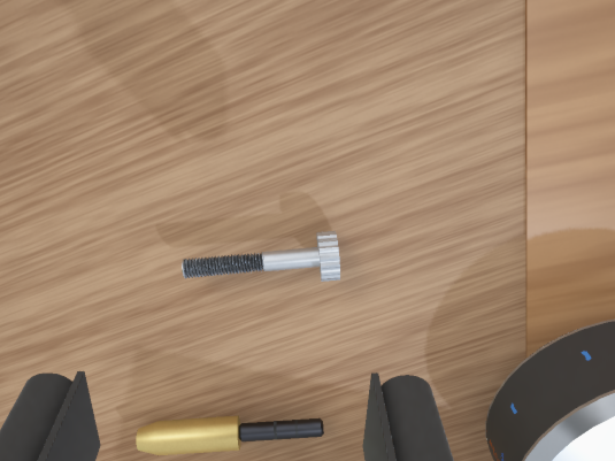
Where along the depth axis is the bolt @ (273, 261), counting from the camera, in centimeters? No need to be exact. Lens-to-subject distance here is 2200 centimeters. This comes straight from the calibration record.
2200 centimeters can't be right. It looks like about 16 centimeters.

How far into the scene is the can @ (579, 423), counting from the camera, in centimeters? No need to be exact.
17 centimeters.

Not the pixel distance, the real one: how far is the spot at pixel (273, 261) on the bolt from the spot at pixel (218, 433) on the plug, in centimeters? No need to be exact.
7 centimeters.

